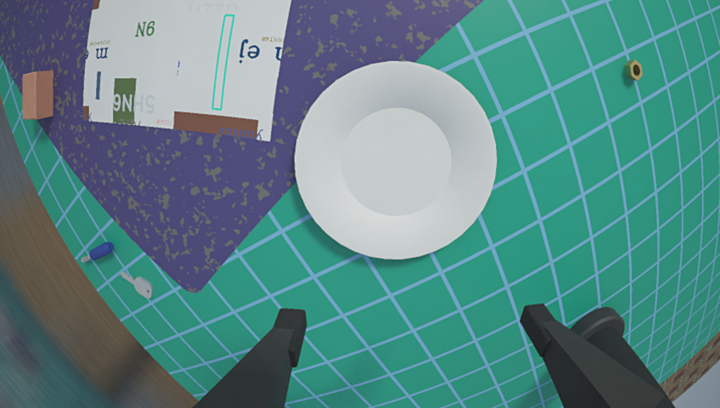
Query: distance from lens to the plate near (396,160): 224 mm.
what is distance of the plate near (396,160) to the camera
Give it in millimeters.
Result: 224 mm.
